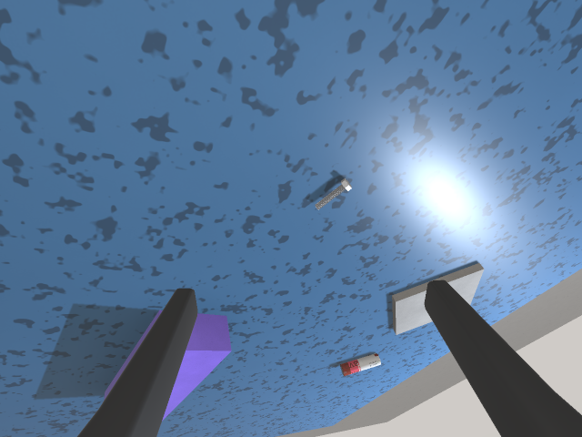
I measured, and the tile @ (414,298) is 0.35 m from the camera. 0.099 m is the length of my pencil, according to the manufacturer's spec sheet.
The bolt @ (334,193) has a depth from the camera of 0.208 m.
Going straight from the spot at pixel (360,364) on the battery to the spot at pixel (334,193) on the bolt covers 0.345 m.
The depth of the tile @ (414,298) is 0.35 m.
